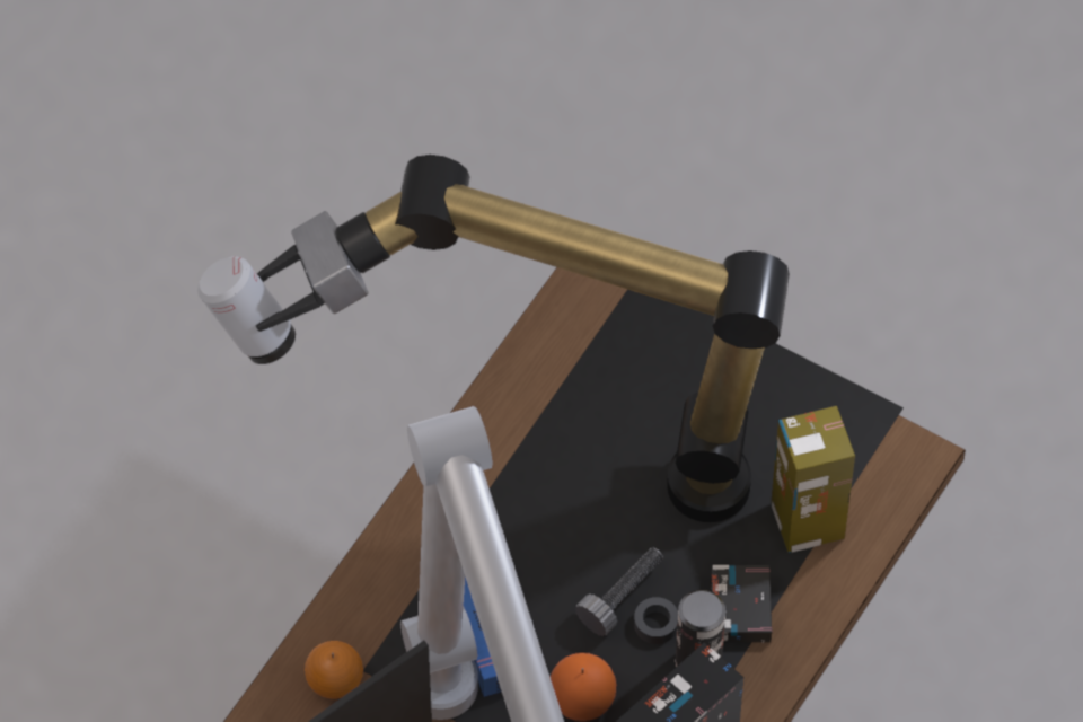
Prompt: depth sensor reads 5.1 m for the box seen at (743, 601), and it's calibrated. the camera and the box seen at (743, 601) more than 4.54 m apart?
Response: Yes

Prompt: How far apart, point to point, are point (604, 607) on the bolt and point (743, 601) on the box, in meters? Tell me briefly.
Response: Between point (604, 607) on the bolt and point (743, 601) on the box, the distance is 0.16 m.

